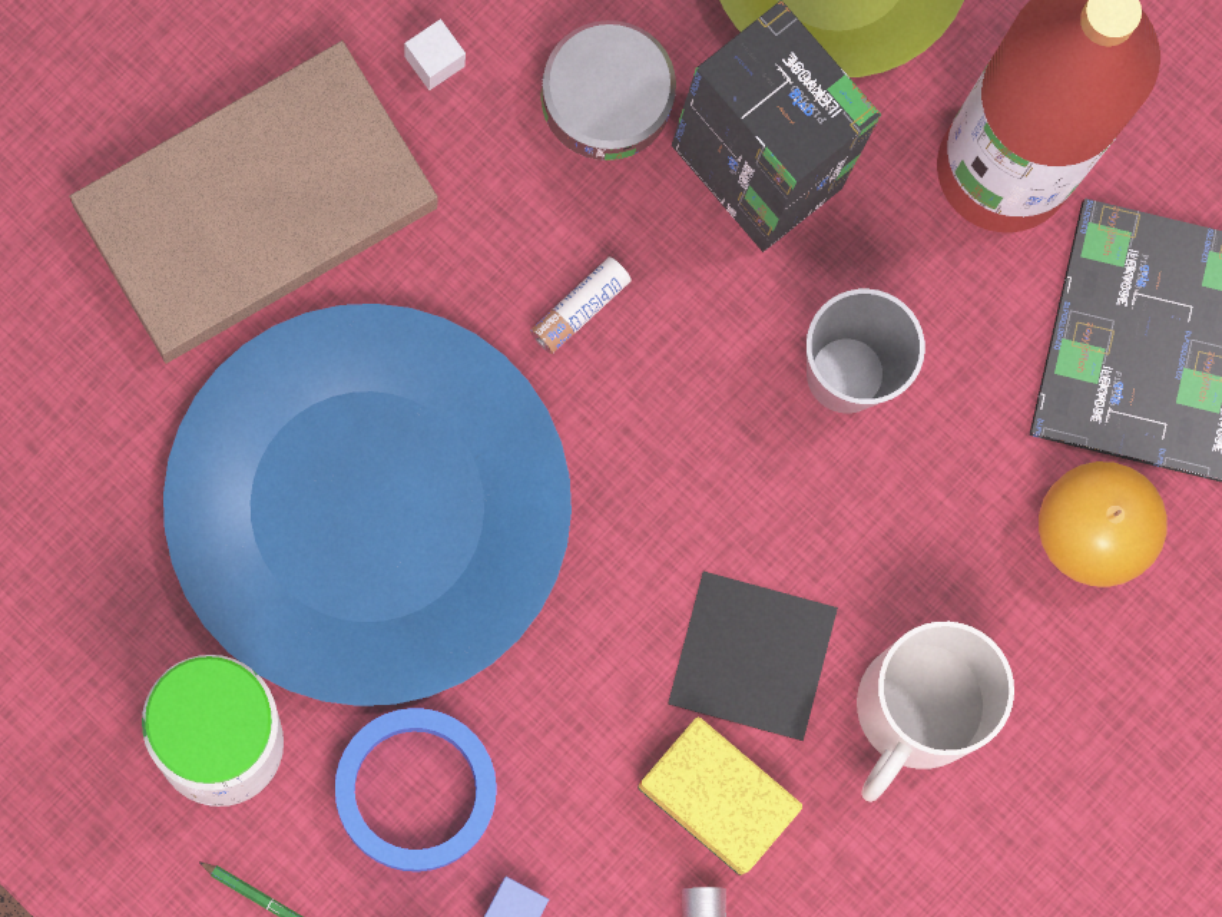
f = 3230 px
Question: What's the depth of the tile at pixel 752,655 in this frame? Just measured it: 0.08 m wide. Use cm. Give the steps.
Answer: True span: about 8.0 cm (from the question)
Endpoints: (685, 637), (820, 674)
Span in pixels = sqrt((820 - 685)^2 + (674 - 637)^2) = 140 px
Depth = focal length * true span / span in pixels = 3230 * 8.0 / 140 = 184.6 cm
